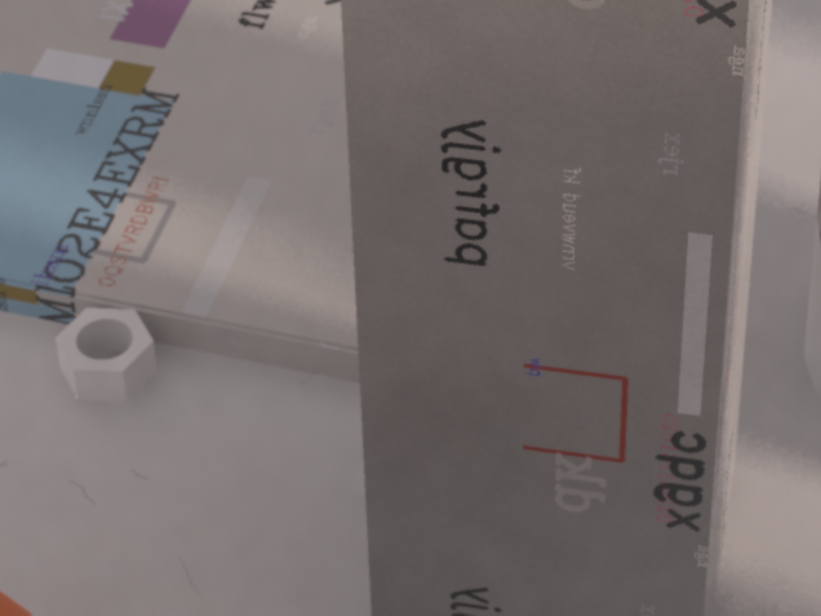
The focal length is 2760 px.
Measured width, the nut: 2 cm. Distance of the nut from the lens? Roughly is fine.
Around 59 cm.
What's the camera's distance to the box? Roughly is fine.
Around 42 cm.
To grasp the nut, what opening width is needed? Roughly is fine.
2 cm.
